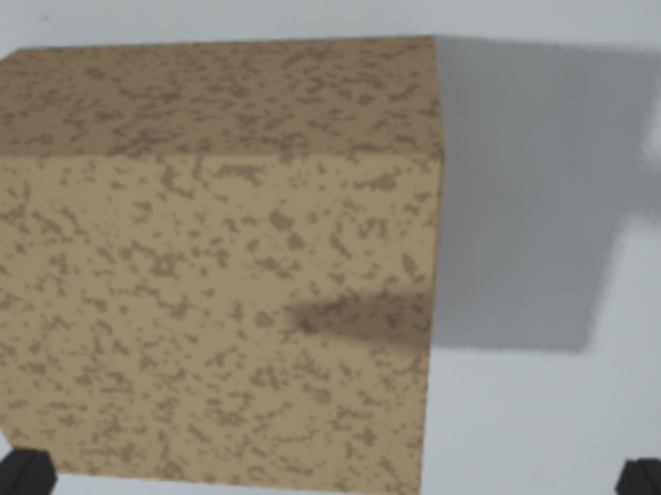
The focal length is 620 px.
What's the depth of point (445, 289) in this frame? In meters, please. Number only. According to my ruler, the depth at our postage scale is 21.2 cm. 0.242
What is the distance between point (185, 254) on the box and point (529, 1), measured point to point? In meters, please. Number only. 0.121
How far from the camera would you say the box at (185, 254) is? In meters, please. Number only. 0.143
